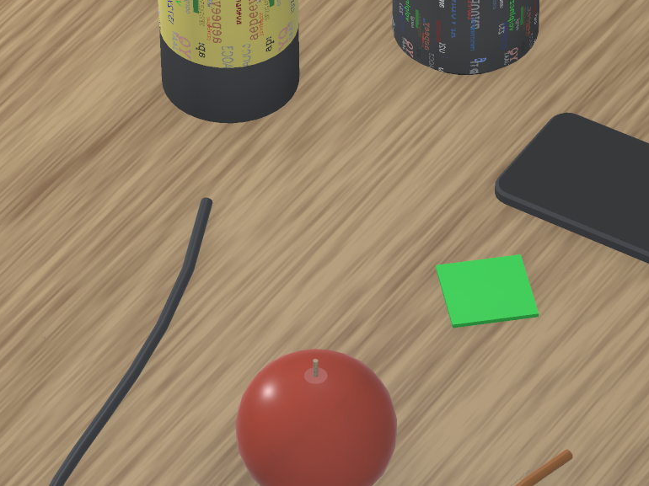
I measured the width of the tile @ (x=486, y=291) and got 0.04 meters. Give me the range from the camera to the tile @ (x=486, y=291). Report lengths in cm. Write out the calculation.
Actual span = 4.0 cm (given)
Edge pixels: (443, 296), (529, 285)
Span in the image = sqrt((529 - 443)**2 + (296 - 285)**2) = 87 px
Focal length ~ 4360 px
Depth = focal length * actual span / span in the image = 4360 * 4.0 / 87 = 200.5 cm
